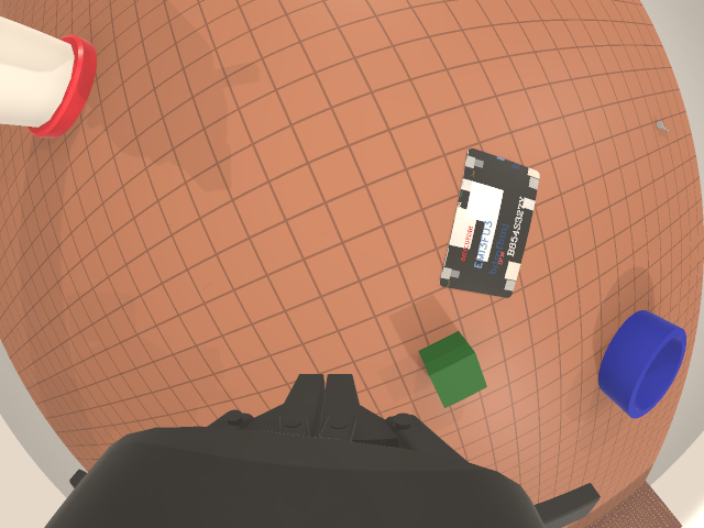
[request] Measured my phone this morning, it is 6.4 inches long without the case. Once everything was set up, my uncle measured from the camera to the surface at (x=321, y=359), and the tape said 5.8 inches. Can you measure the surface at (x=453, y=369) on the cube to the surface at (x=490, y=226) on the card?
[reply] approx. 2.7 inches
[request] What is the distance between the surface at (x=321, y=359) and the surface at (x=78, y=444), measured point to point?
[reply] approx. 12.1 inches
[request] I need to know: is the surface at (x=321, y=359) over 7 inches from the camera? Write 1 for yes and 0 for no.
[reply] 0
